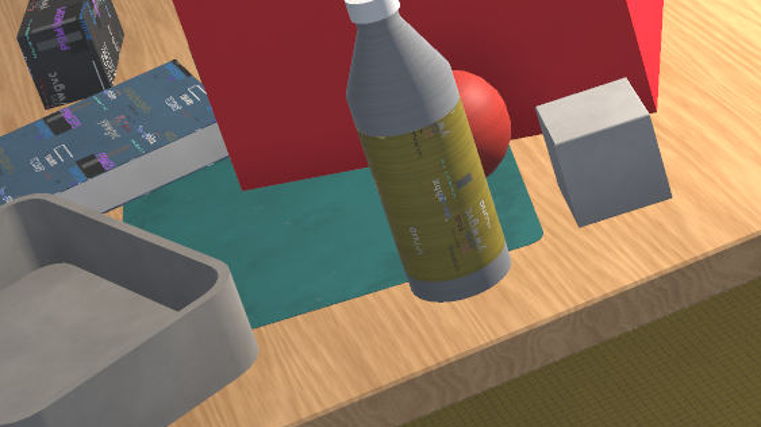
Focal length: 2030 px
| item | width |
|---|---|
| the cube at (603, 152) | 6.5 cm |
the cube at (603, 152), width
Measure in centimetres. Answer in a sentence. You said it's 6.5 cm.
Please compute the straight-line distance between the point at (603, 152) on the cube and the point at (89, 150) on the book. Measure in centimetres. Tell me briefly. Straight line: 45 cm.
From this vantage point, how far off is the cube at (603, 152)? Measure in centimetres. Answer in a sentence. The camera is 124.6 cm from the cube at (603, 152).
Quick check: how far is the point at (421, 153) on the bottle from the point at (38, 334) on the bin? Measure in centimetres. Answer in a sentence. I get 32.3 cm.
